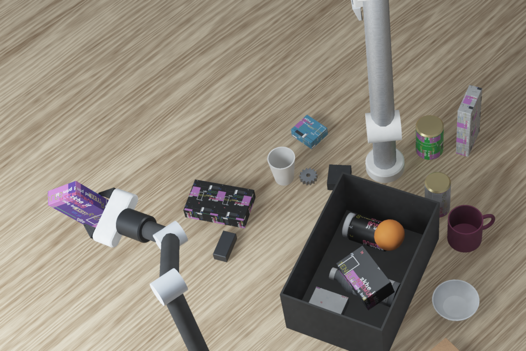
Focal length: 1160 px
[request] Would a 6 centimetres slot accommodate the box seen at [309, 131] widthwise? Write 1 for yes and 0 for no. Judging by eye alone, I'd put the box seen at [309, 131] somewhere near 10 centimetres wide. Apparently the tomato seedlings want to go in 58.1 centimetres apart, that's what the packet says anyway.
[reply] 0
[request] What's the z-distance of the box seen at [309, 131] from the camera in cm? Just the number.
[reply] 320
